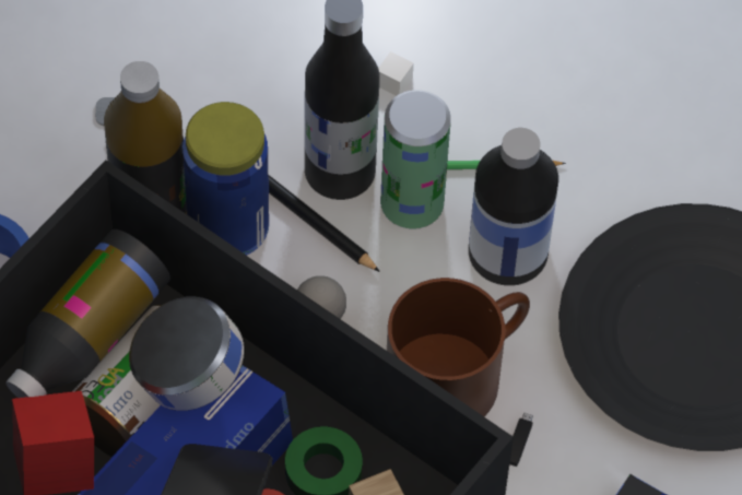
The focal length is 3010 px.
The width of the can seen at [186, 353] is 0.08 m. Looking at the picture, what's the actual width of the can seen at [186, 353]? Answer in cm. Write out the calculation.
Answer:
Actual size = 8.0 cm (given)
There's nothing to calculate: the width is 8.0 cm.
